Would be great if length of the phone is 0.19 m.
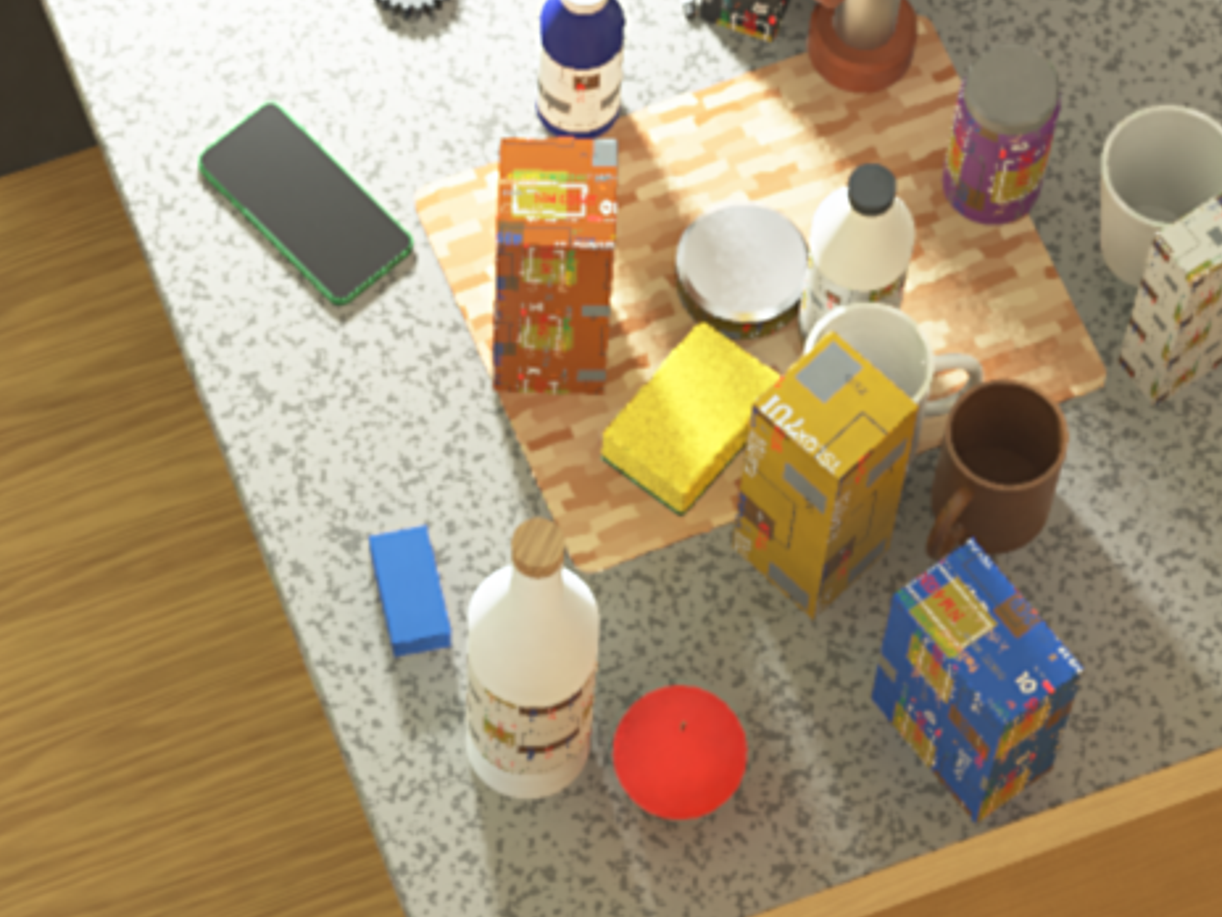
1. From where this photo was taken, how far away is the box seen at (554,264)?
Maybe 3 m.
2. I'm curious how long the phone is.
Roughly 0.14 m.
